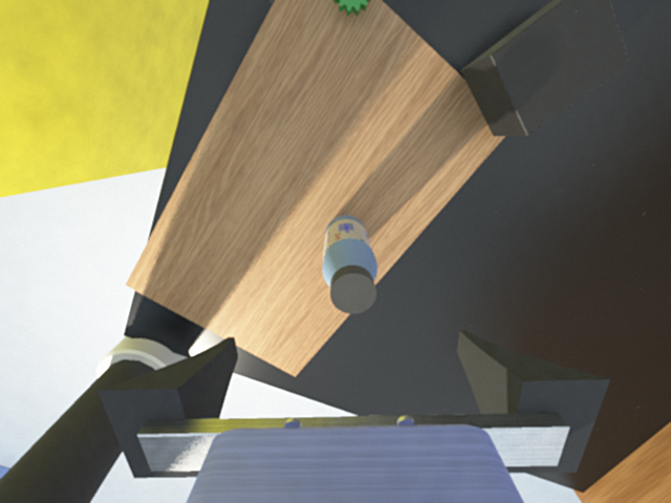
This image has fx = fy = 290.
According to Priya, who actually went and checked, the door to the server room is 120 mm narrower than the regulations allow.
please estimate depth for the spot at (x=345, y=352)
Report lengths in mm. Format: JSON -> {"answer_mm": 361}
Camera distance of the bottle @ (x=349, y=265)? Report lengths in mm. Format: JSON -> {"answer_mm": 194}
